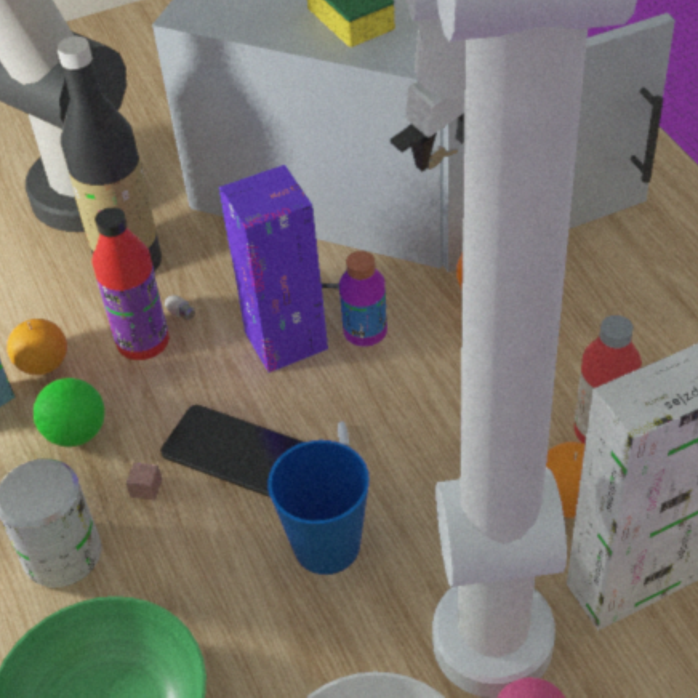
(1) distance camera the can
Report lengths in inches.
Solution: 43.9 inches
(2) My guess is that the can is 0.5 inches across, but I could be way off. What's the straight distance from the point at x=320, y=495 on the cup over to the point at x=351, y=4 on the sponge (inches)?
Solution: 19.5 inches
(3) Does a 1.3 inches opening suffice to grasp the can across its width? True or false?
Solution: False
